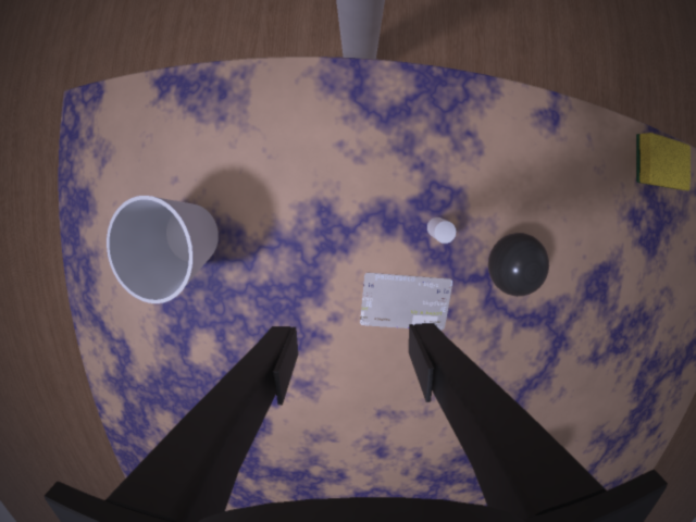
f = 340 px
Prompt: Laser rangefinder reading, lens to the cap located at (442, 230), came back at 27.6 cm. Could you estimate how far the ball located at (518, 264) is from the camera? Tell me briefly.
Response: 25.7 cm.

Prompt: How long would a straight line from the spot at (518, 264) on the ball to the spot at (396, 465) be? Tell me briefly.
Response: It comes to 29.5 cm.

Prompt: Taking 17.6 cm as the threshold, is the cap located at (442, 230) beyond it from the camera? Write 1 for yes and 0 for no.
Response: 1

